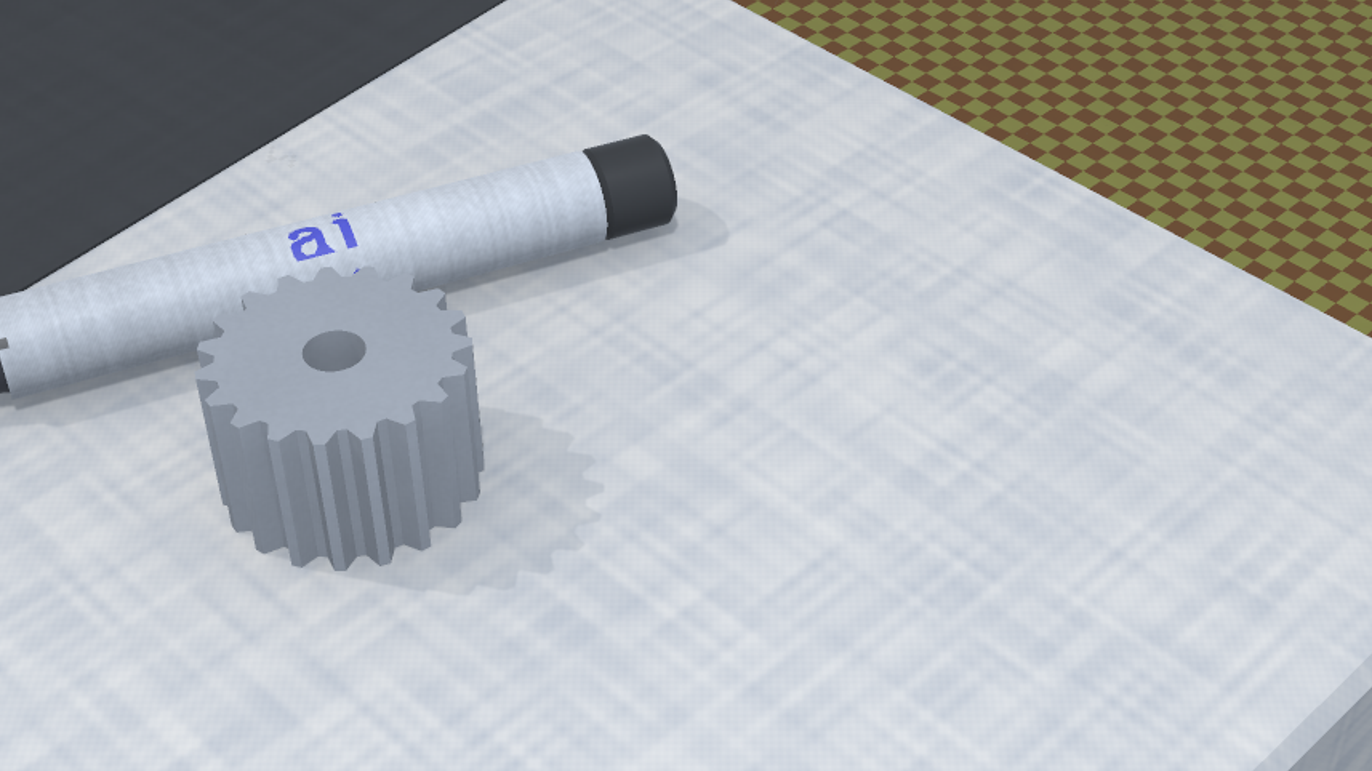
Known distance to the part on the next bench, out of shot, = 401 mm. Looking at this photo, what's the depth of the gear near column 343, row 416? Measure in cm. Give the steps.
True size ~ 3.0 cm
Edge pixels: (208, 435), (478, 400)
Size in pixels = sqrt((478 - 208)**2 + (435 - 400)**2) = 272 px
Focal length ~ 2130 px
Distance from the camera = focal length * true size / size in pixels = 2130 * 3.0 / 272 = 23.5 cm
